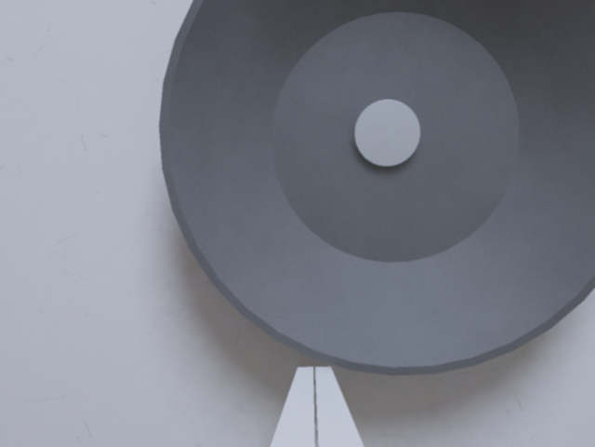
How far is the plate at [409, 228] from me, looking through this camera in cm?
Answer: The plate at [409, 228] sits about 17.8 cm away.
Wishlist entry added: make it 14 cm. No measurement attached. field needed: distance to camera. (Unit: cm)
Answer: It's 17.8 cm away.
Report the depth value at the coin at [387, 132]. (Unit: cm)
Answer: It's roughly 17.2 cm from the lens.
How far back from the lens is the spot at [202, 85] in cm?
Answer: It's about 16 cm away.
